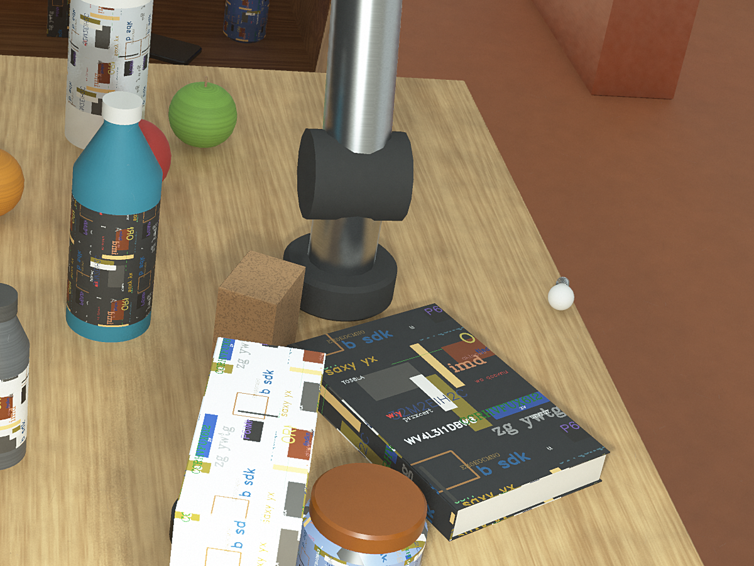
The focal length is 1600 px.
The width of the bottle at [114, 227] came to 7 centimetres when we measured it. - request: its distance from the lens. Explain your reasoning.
True size ≈ 7.0 cm, as given
Edges: (70, 213), (158, 220)
Size in pixels = √((158 - 70)² + (220 - 213)²) = 88 px
Distance from the camera = focal length × true size / size in pixels = 1600 × 7.0 / 88 = 127.3 cm
